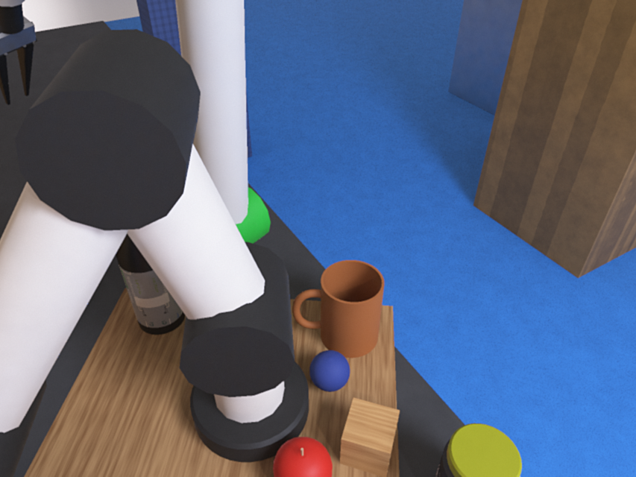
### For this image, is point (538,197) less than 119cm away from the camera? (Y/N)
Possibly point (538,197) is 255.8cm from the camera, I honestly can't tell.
N

